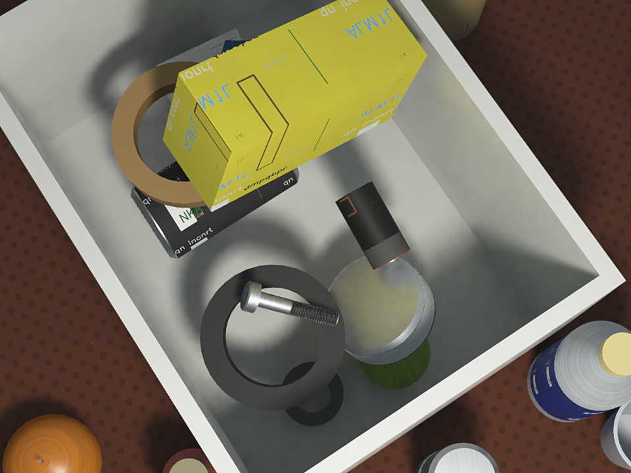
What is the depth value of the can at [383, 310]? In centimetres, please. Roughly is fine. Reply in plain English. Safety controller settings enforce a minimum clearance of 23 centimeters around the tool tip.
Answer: It's roughly 91 centimeters from the lens.
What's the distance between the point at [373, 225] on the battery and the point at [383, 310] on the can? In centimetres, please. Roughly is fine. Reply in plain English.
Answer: It comes to 7 centimeters.
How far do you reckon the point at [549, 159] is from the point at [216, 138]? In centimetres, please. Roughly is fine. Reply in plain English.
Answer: My estimate is 39 centimeters.
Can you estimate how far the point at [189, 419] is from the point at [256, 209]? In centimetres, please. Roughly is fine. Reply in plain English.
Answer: They're about 30 centimeters apart.
